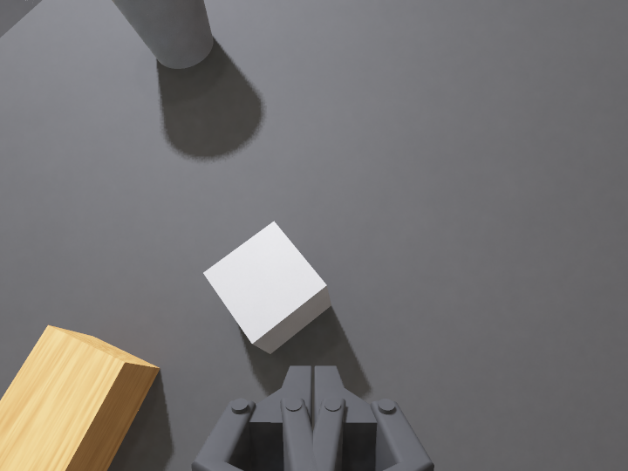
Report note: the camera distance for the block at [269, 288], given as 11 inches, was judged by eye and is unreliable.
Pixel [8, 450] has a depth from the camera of 7.5 inches.
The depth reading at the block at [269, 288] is 7.9 inches.
